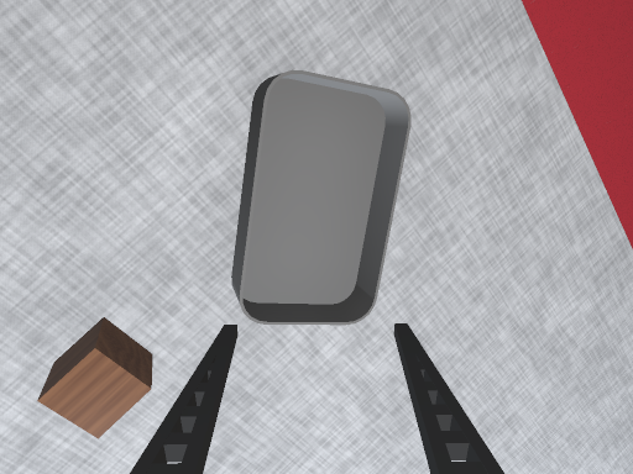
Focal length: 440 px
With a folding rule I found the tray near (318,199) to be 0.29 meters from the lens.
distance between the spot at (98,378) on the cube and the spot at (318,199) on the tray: 0.164 meters
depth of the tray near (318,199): 0.29 meters
